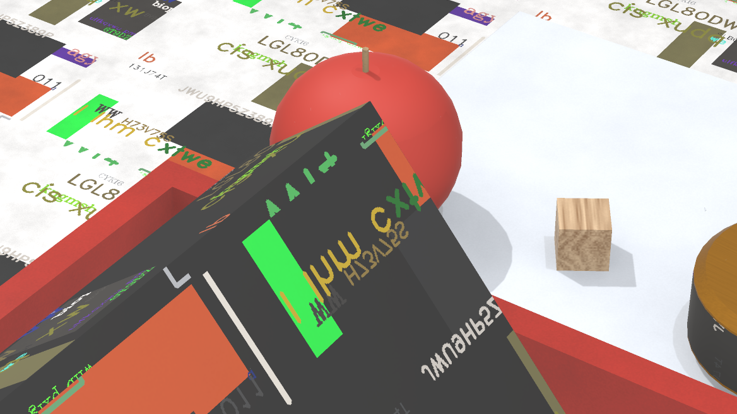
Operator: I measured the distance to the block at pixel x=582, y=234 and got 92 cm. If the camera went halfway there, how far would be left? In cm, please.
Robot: That comes to 46 cm.
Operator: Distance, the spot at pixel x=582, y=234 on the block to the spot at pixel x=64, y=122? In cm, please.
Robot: 170 cm
